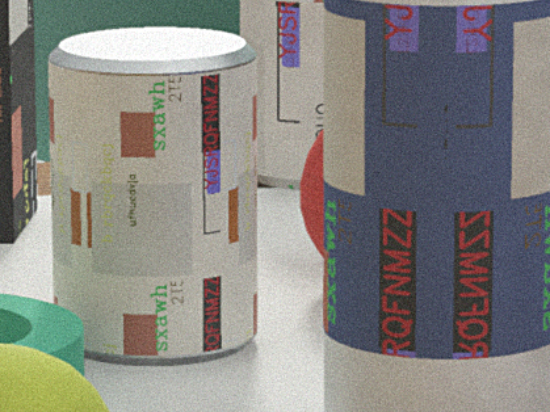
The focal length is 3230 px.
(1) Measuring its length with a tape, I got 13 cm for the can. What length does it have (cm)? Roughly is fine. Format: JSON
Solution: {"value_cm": 13}
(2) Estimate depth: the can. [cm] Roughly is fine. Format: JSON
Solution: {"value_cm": 119}
